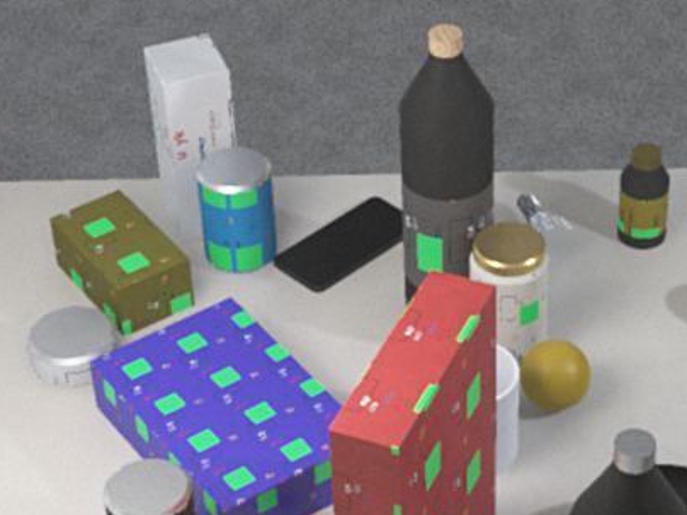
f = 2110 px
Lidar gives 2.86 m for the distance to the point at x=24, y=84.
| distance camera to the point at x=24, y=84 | 2.86 m |
